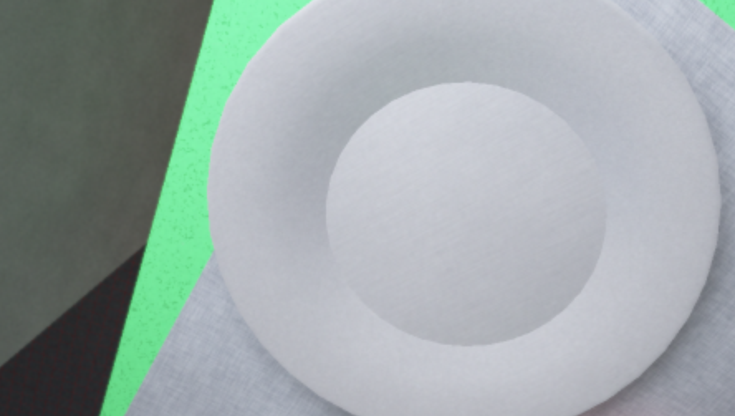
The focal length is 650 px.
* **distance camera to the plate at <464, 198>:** 34.2 cm
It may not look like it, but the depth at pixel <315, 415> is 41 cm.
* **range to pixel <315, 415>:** 41 cm
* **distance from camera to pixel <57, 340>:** 121.7 cm
